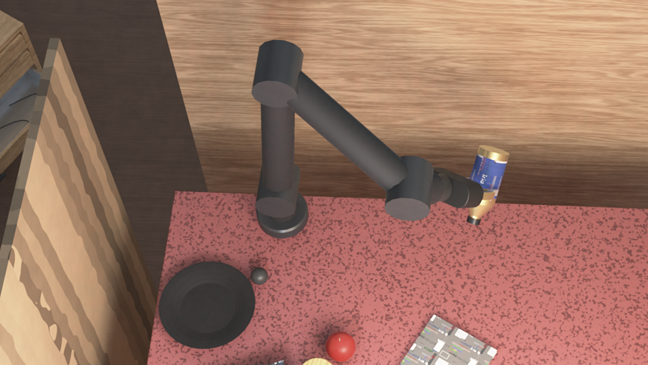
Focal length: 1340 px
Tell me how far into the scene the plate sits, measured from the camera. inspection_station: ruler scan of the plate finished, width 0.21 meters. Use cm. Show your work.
Physical size = 21.0 cm (from the question)
Endpoints: (160, 320), (253, 289)
Apparent size = √((253 − 160)² + (320 − 289)²) = 98 px
Depth = focal length × physical size / apparent size = 1340 × 21.0 / 98 = 287.1 cm
